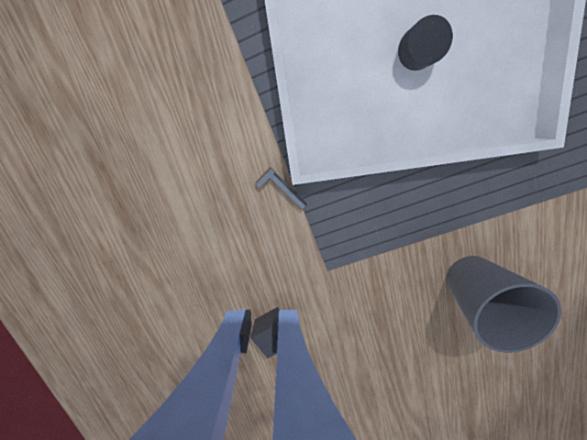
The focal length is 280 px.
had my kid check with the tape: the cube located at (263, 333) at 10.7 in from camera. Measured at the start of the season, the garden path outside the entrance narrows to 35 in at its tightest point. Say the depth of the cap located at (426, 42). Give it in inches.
7.6
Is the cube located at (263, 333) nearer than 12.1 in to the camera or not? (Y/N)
Y
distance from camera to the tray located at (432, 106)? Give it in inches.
8.9
